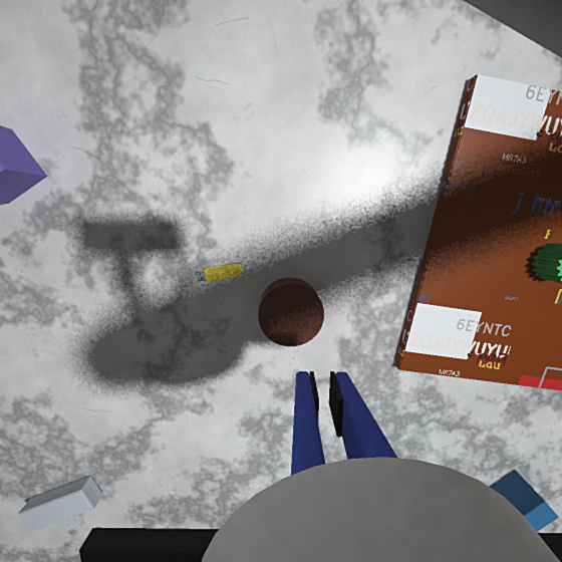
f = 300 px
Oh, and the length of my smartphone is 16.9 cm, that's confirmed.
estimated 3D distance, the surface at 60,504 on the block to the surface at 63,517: 1.5 cm
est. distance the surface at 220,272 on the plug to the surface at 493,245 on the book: 22.6 cm
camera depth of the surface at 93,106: 22.5 cm
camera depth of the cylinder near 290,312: 24.1 cm
